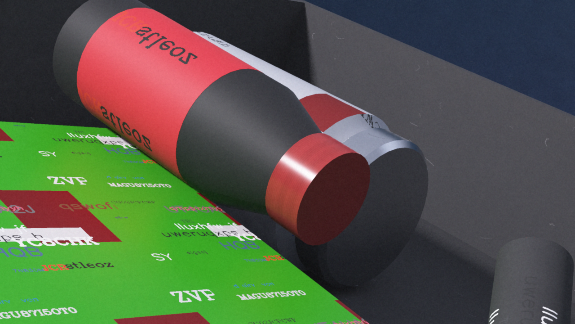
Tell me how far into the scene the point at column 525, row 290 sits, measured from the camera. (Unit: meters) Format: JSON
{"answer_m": 0.224}
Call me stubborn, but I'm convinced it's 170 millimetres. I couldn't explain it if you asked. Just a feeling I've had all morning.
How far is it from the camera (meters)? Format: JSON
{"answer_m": 0.224}
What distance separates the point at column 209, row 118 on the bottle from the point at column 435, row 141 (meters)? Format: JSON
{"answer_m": 0.196}
